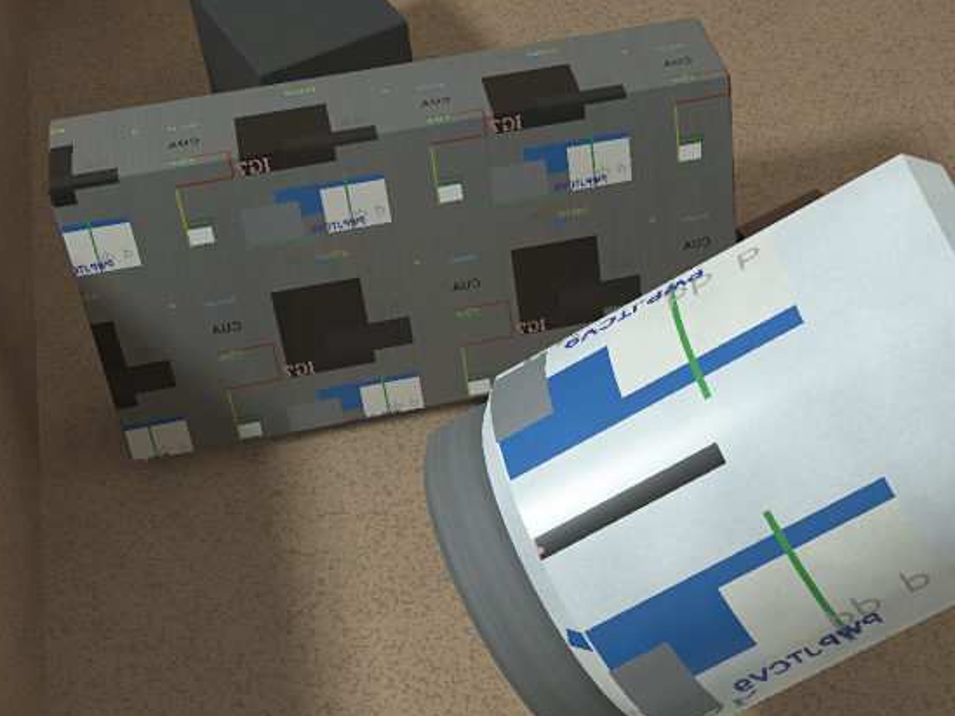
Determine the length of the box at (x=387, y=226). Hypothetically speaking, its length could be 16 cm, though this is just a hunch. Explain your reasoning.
Depth: about 52.2 cm
Opposite edges: (81, 292), (733, 188)
Size in pixels = sqrt((733 - 81)^2 + (292 - 188)^2) = 660 px
Focal length: about 1880 px
True size = depth * size in pixels / focal length = 52.2 * 660 / 1880 = 18.3 cm
